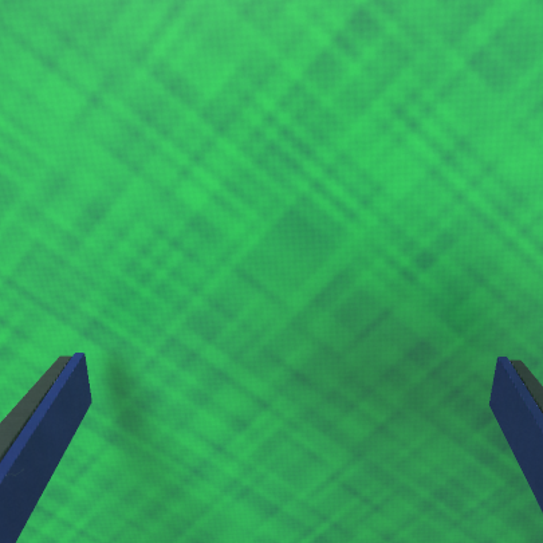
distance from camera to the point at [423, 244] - 98 millimeters
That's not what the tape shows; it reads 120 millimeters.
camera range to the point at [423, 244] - 120 millimeters
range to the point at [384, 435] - 144 millimeters
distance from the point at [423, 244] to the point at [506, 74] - 40 millimeters
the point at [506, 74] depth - 103 millimeters
